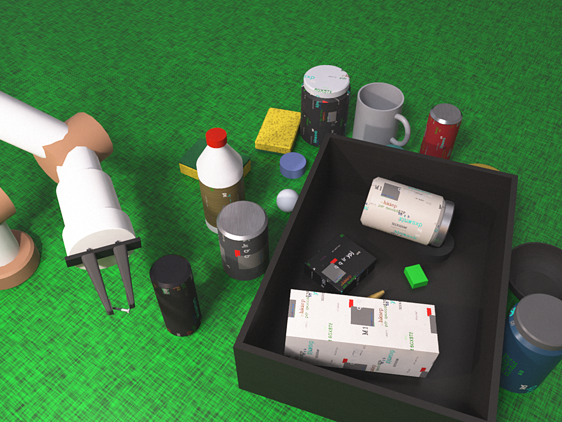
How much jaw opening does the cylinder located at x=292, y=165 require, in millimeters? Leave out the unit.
46
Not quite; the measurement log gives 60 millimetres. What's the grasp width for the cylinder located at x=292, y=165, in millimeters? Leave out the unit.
60
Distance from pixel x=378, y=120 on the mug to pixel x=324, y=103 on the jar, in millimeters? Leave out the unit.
132
